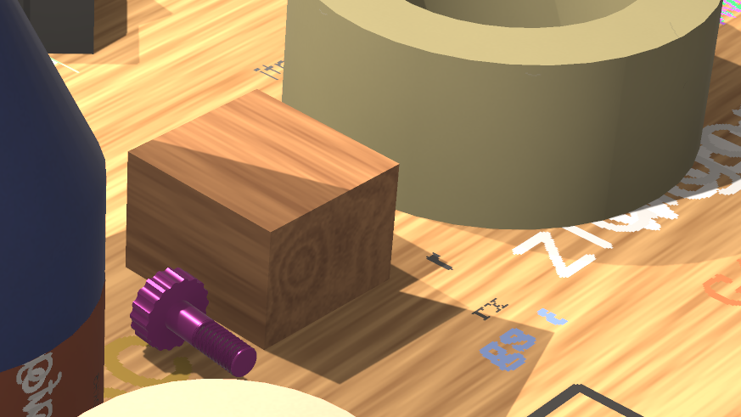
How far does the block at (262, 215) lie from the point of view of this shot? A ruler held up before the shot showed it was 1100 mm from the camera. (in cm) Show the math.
Distance from the camera ≈ 110.0 cm (from the question)
Answer: 110.0 cm
